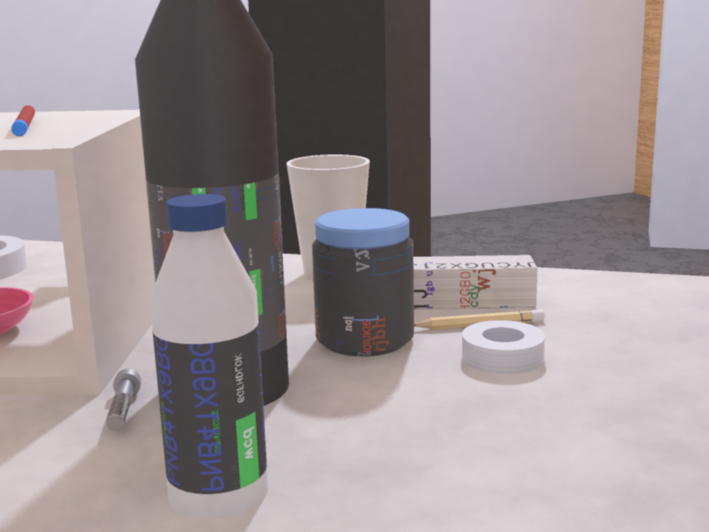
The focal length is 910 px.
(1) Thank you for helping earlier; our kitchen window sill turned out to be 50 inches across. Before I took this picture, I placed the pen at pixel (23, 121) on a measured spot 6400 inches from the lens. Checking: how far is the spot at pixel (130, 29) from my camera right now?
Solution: 136.9 inches
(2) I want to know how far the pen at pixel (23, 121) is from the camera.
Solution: I think there's been a mix-up: it looks like 26.3 inches, not 6400 inches.
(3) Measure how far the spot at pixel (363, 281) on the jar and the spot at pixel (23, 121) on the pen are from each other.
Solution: 10.8 inches
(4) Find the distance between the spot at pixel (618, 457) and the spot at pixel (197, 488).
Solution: 9.8 inches
